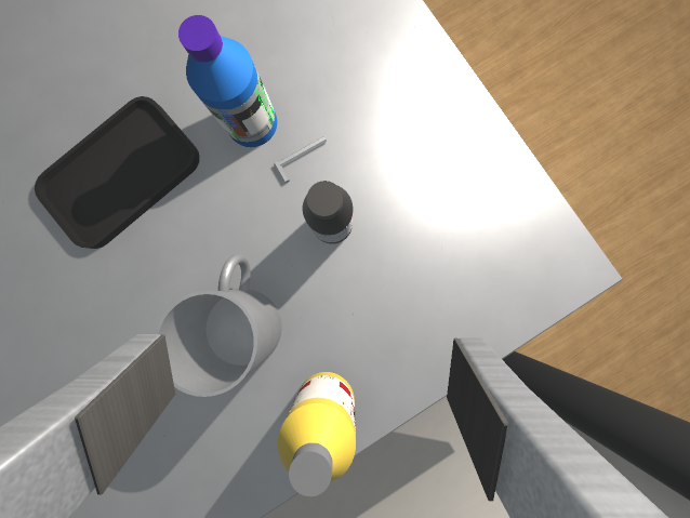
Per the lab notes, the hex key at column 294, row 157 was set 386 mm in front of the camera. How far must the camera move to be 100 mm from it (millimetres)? 286 mm
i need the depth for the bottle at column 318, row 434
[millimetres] 250 mm
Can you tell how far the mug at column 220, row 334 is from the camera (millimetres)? 373 mm
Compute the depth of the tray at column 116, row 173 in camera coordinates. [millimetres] 391 mm
